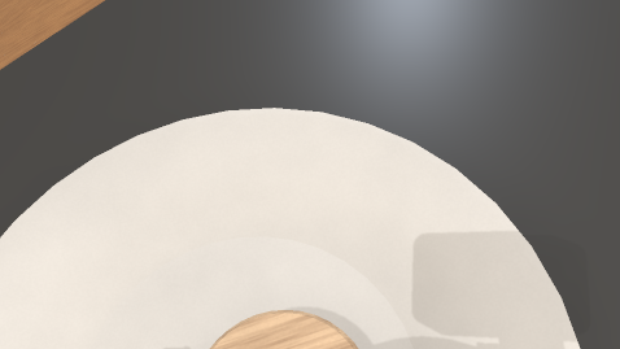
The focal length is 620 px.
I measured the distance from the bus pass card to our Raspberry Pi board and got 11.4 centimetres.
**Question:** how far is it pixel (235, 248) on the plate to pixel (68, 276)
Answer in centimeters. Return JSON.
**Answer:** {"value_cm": 5.4}

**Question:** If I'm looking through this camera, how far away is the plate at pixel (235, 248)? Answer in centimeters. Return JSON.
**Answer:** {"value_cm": 20.5}

